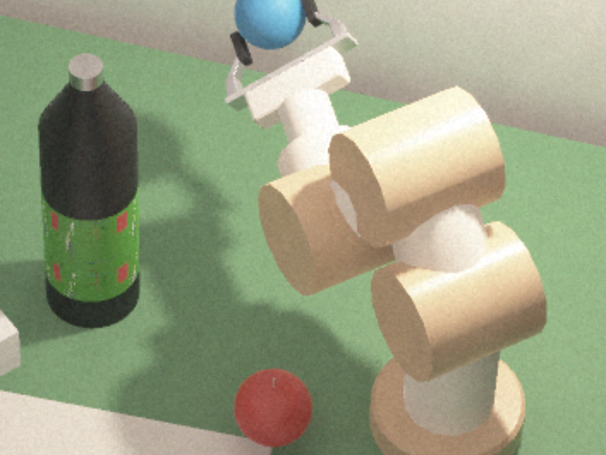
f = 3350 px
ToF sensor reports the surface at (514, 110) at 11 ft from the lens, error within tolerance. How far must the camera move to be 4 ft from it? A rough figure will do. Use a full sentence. Going by the figure you gave, it's 7 ft.
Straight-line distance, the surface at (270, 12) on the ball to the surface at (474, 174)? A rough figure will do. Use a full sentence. As the crow flies, the surface at (270, 12) on the ball to the surface at (474, 174) is 1 ft.
